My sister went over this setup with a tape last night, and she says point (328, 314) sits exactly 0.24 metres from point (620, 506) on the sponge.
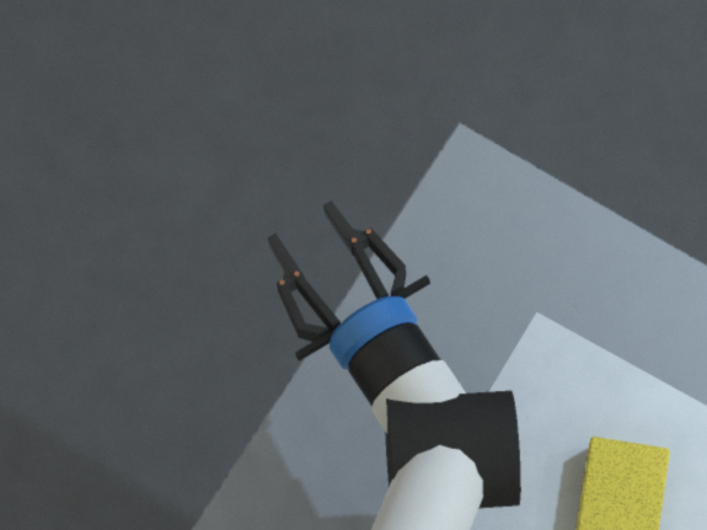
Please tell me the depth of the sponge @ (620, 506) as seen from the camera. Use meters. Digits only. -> 3.11
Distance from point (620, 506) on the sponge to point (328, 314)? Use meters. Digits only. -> 0.24
